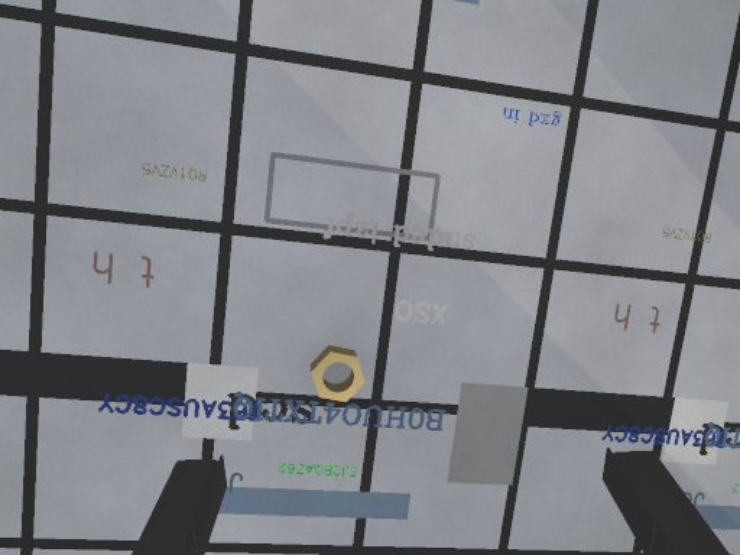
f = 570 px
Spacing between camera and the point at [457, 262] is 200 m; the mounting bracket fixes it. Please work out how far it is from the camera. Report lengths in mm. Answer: I think there's been a mix-up: it looks like 199 mm, not 200 m.
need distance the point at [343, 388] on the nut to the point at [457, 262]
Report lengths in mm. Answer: 58 mm
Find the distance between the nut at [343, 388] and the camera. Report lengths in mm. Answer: 194 mm
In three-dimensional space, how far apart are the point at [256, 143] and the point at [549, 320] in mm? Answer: 120 mm
